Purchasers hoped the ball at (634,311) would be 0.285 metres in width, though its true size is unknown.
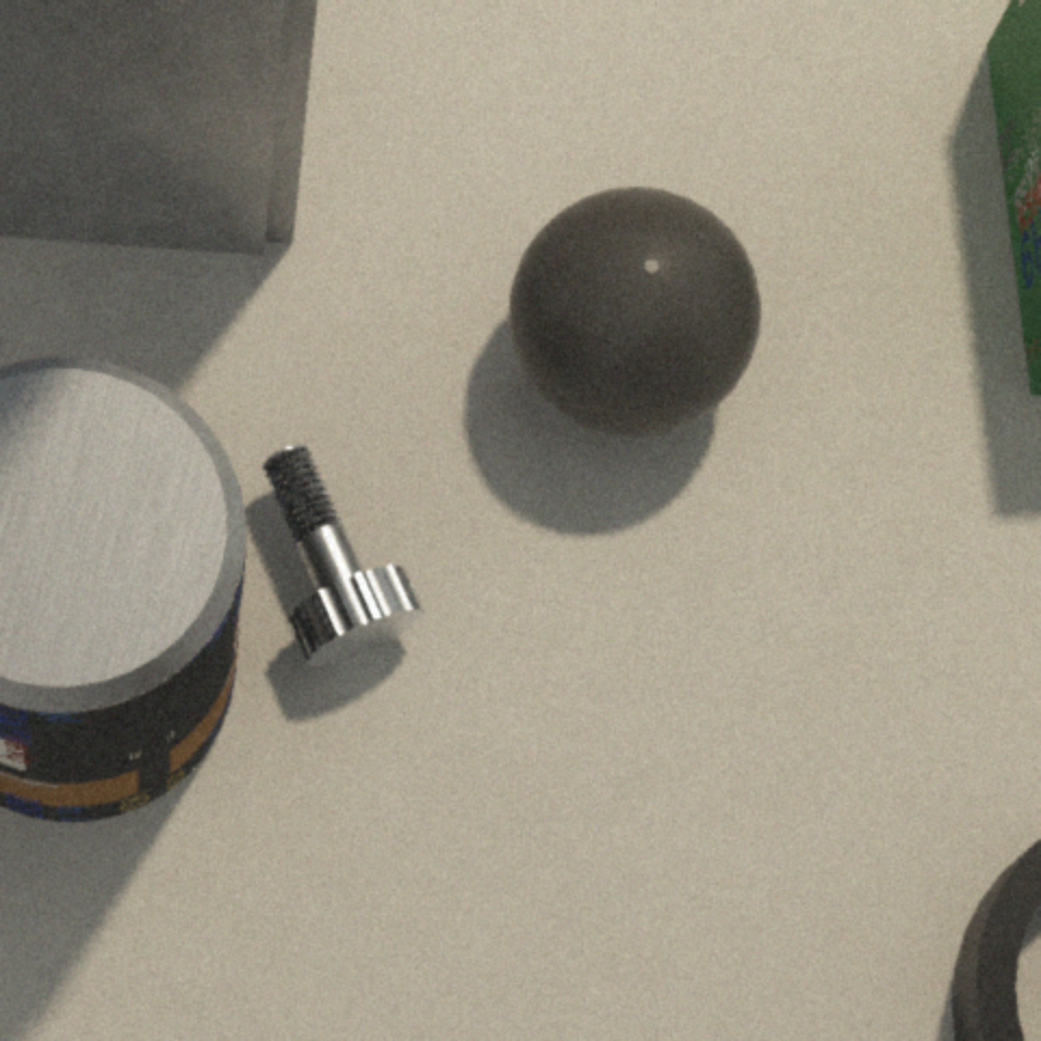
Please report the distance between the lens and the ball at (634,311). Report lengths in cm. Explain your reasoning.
Real span ≈ 5.5 cm
Opposite edges: (546, 401), (722, 224)
Span in pixels = √((722 - 546)² + (401 - 224)²) = 250 px
Focal length ≈ 3430 px
Depth = focal length · real span / span in pixels = 3430 · 5.5 / 250 = 75.5 cm
